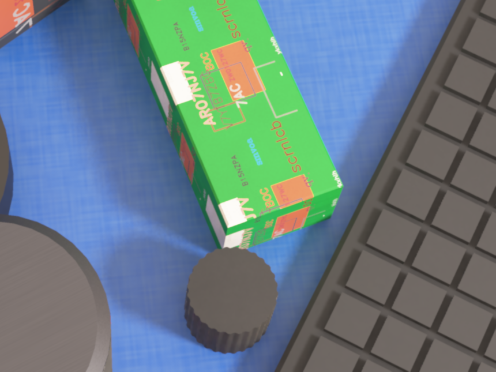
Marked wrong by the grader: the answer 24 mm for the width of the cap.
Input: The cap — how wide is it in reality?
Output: 33 mm
